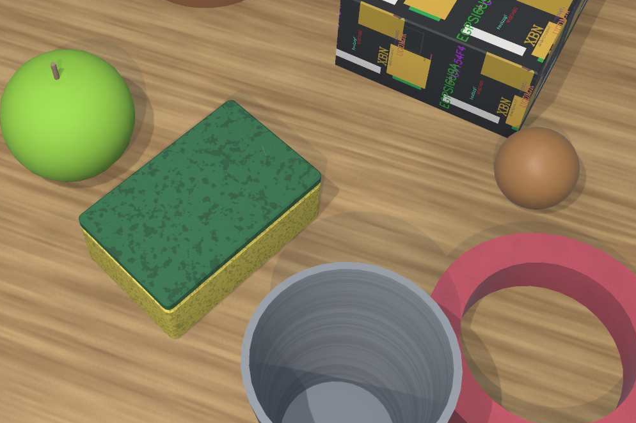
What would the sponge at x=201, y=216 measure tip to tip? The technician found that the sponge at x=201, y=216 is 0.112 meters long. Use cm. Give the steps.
True size = 11.2 cm (from the question)
No estimate is needed, so the answer is 11.2 cm.
